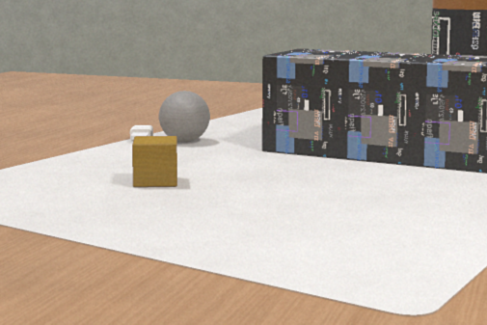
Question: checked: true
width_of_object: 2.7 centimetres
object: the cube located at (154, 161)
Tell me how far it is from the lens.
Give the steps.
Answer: Real size ≈ 2.7 cm (given)
Edge pixels: (132, 161), (176, 161)
Size in the image = 176 − 132 = 44 px
Focal length ≈ 880 px
Depth = focal length × real size / size in the image = 880 × 2.7 / 44 = 54.0 cm
